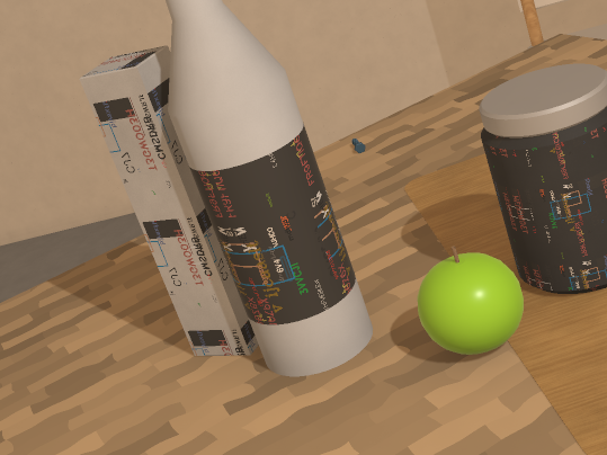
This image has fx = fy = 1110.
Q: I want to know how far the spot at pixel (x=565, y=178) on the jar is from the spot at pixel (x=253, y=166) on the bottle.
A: Approx. 0.184 m.
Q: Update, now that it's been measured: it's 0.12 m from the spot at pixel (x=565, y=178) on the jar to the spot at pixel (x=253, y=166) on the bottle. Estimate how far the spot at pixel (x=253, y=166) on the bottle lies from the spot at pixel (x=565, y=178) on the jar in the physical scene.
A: 0.12 m.
